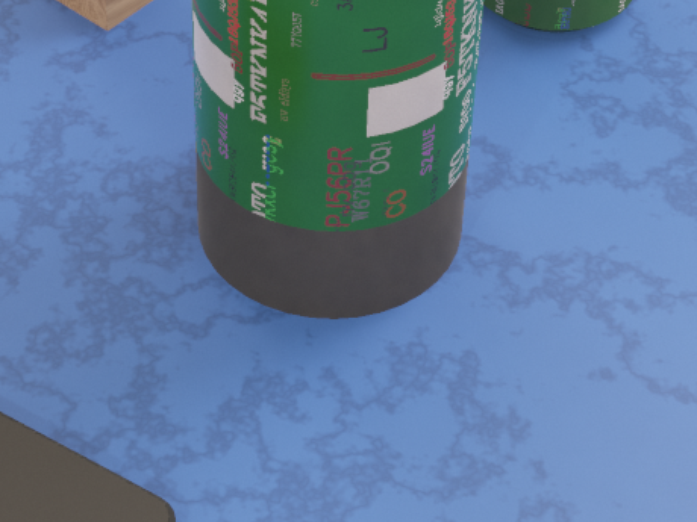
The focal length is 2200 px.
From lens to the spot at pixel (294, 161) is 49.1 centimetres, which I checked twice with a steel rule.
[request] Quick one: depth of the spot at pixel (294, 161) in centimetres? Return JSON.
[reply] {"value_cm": 49.1}
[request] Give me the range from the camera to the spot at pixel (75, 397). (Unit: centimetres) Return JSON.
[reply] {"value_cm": 50.8}
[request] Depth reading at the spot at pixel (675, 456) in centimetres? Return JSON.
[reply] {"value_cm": 50.1}
